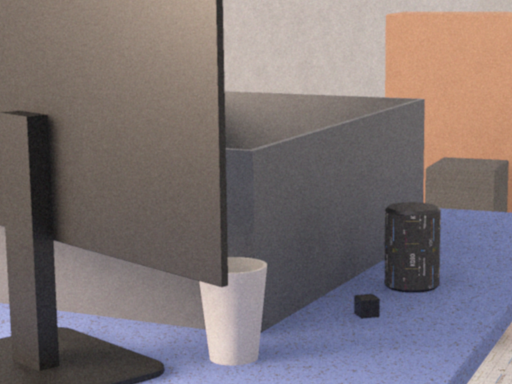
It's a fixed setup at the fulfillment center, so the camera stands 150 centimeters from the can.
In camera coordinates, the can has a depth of 150 centimeters.
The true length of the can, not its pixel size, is 11 centimeters.
